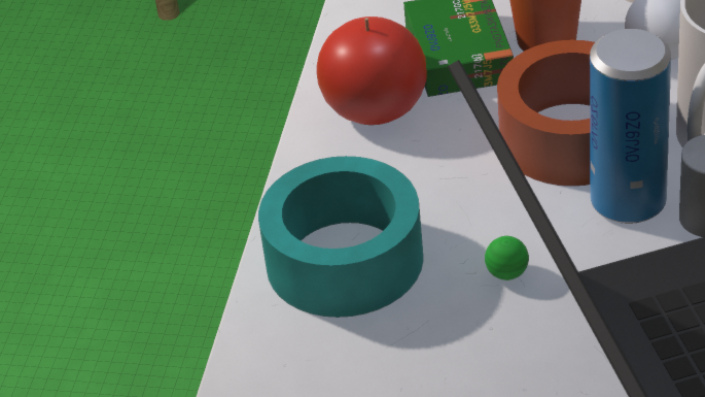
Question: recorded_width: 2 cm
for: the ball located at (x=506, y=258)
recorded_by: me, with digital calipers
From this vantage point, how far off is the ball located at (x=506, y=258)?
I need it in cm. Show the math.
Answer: True size = 2.0 cm (your figure)
Opposite edges: (485, 258), (528, 258)
Size in pixels = 528 - 485 = 43 px
Focal length ~ 1990 px
Depth = focal length * true size / size in pixels = 1990 * 2.0 / 43 = 92.6 cm
